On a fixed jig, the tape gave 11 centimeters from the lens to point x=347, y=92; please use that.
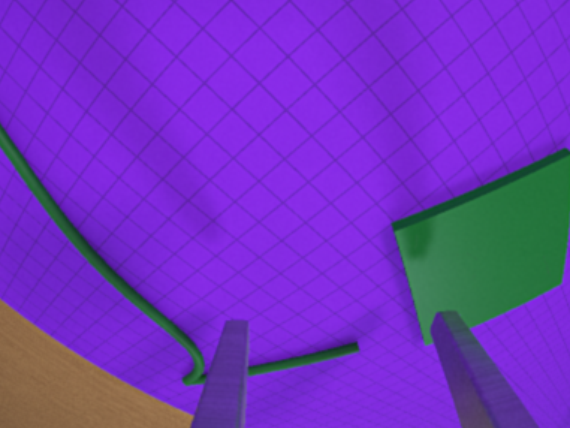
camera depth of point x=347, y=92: 11 centimeters.
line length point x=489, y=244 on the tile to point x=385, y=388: 12.2 centimeters.
